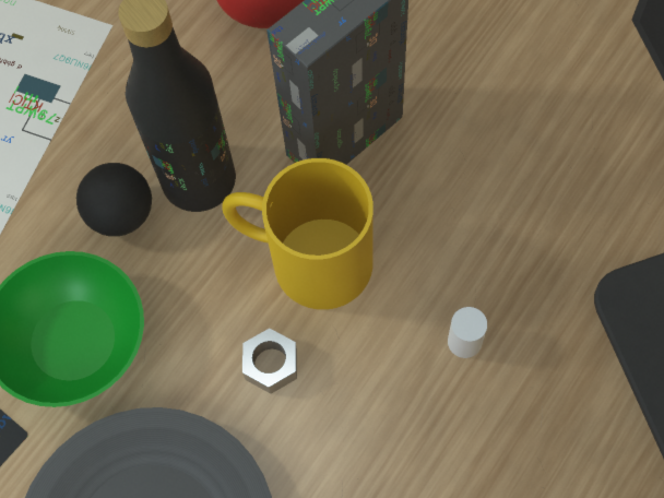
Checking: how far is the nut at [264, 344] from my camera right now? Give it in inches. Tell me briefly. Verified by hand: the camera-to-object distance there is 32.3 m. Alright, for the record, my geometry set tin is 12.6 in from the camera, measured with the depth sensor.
32.3 m can't be right. It looks like about 32.3 in.

